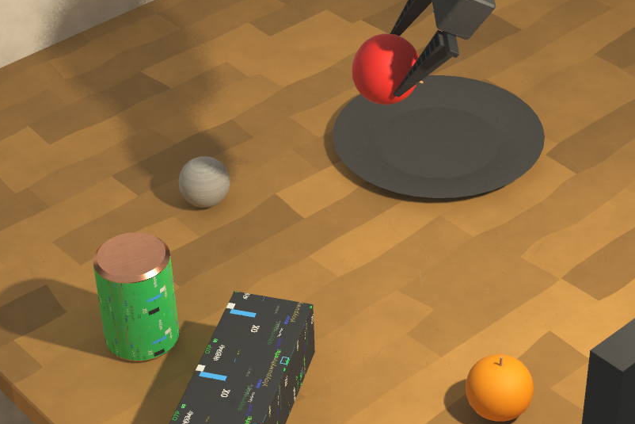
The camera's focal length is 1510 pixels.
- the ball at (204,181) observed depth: 1.64 m
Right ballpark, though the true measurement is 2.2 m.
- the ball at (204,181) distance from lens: 2.2 m
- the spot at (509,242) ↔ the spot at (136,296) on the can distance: 0.57 m
